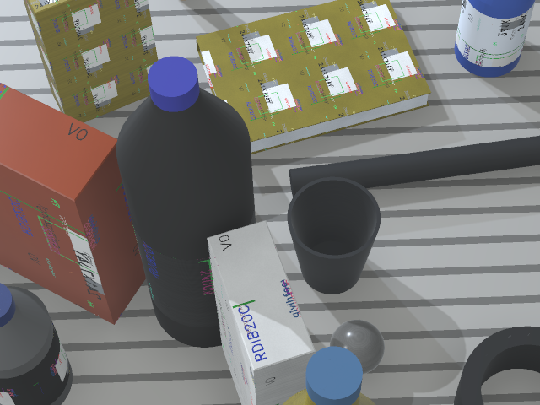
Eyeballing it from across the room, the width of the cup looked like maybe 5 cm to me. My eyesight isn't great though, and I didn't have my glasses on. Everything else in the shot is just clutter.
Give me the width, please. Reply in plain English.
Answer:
It measures about 6.8 cm.
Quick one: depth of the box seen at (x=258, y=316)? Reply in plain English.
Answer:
Around 79 cm.
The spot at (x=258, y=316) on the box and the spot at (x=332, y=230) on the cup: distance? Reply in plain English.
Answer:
It comes to 23.7 cm.
